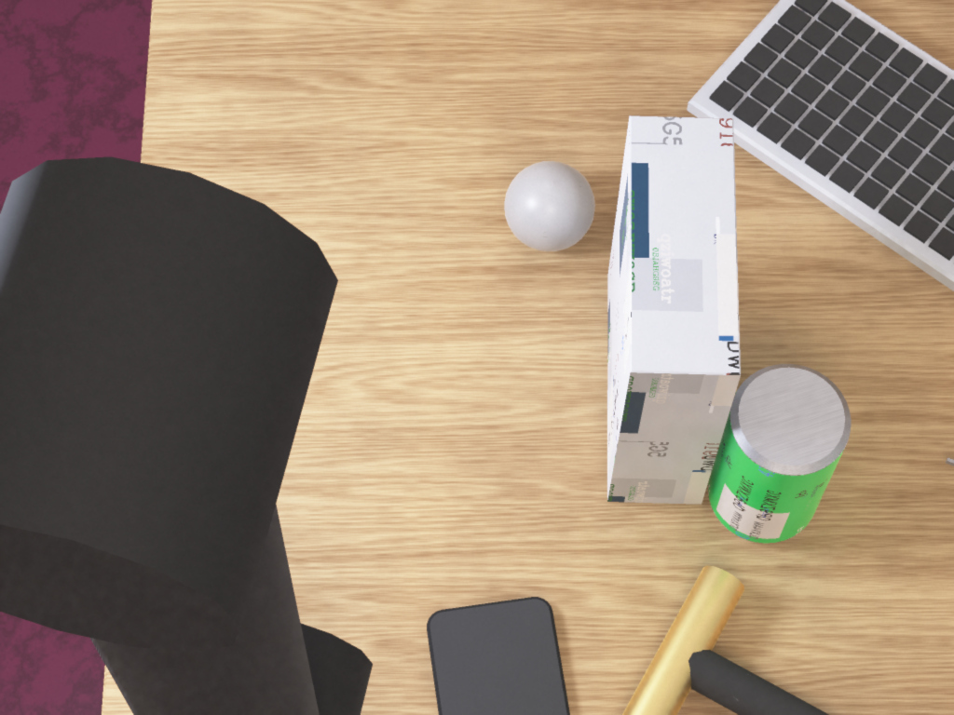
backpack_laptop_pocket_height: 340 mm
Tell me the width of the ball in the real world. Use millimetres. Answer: roughly 56 mm
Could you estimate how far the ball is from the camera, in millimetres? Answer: Roughly 1201 mm from the viewpoint.
